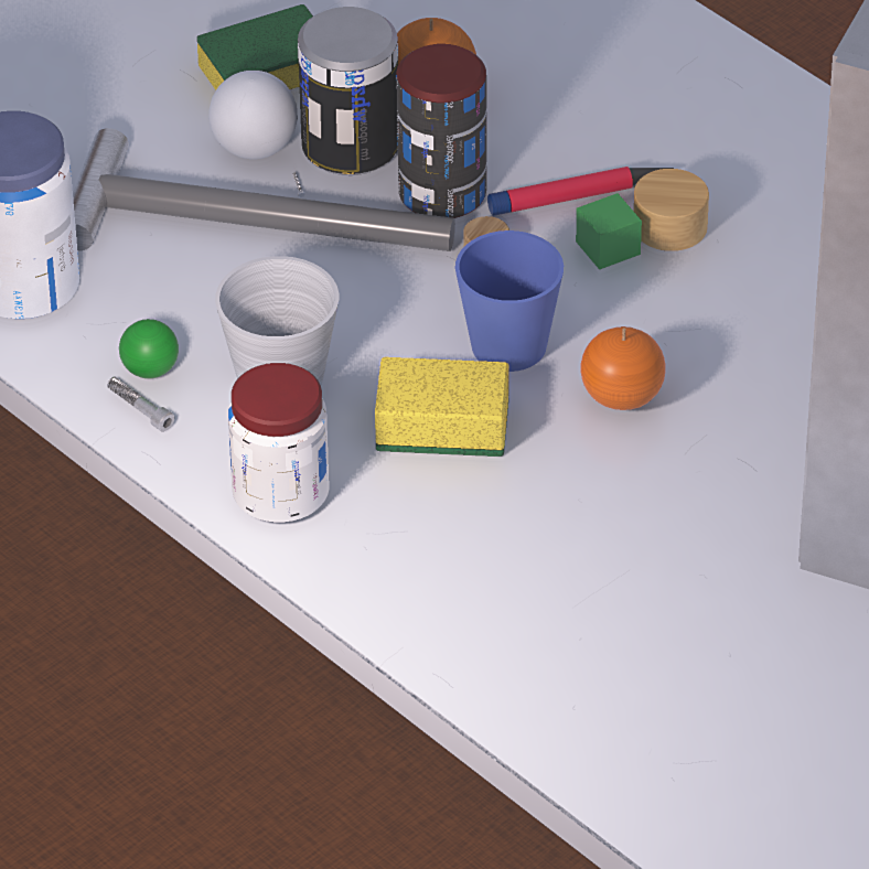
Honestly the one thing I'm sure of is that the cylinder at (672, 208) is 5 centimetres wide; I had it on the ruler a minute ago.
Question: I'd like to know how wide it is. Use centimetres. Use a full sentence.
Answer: The width across the cylinder at (672, 208) works out to 5 centimetres.

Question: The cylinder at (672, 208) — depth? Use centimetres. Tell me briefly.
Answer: The depth at the cylinder at (672, 208) is 316 centimetres.

